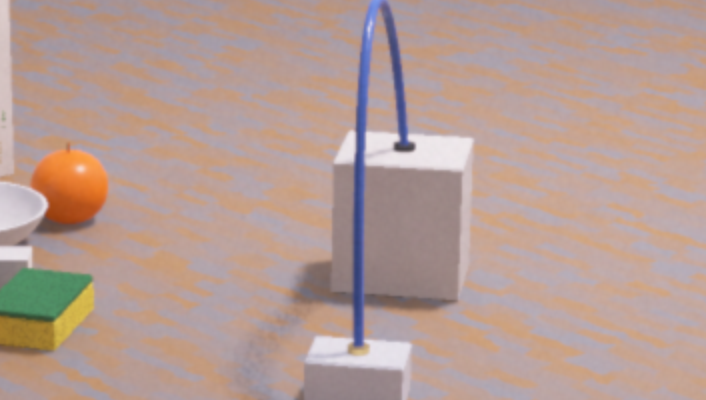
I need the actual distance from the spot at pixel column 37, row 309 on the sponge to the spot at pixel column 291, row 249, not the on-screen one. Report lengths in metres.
Around 0.32 meters, point to point.

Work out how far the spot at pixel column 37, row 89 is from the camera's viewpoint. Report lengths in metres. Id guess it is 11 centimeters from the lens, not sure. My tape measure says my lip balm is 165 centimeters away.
The camera is 2.93 meters from the spot at pixel column 37, row 89.

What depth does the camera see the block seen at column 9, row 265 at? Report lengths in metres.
Approximately 2.34 meters.

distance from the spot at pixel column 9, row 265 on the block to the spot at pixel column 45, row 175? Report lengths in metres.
Around 0.17 meters.

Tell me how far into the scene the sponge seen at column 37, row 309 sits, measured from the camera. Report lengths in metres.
It's 2.23 meters away.

